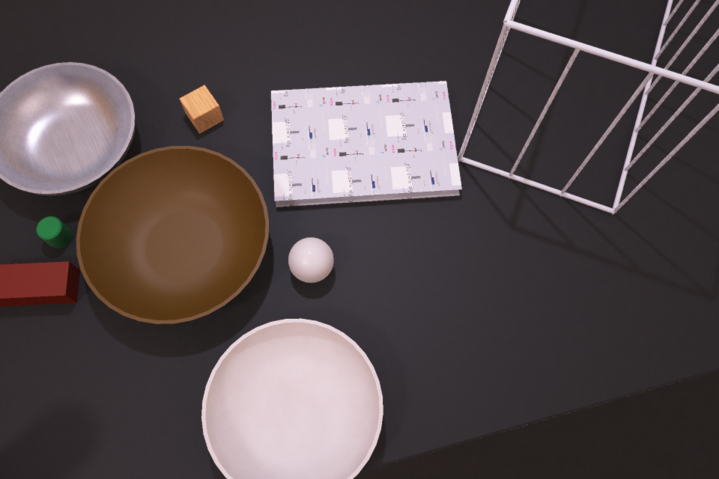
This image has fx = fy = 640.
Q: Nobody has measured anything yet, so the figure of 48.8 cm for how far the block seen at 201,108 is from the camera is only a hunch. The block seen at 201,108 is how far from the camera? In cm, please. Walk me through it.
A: Real span: about 3.0 cm
Opposite edges: (188, 116), (216, 101)
Span in pixels = sqrt((216 - 188)^2 + (116 - 101)^2) = 32 px
Depth = focal length * real span / span in pixels = 640 * 3.0 / 32 = 60.0 cm
